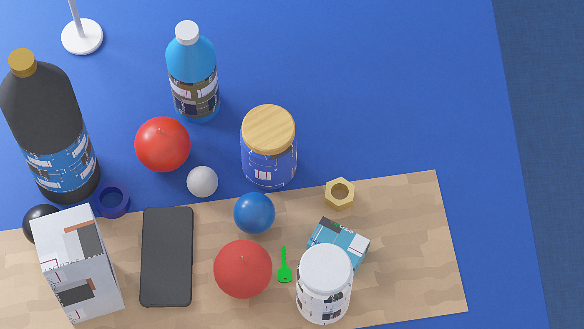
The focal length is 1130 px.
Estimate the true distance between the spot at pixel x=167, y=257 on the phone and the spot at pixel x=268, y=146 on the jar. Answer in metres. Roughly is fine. 0.2 m
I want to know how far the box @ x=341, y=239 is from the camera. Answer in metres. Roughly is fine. 1.5 m
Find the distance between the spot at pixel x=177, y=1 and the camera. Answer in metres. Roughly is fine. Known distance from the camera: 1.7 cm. 1.7 cm can't be right. It looks like about 1.7 m.
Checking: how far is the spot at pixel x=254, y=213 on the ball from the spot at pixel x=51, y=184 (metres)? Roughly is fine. 0.3 m
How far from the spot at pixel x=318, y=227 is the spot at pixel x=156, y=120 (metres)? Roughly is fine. 0.3 m
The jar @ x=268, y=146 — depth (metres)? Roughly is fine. 1.4 m
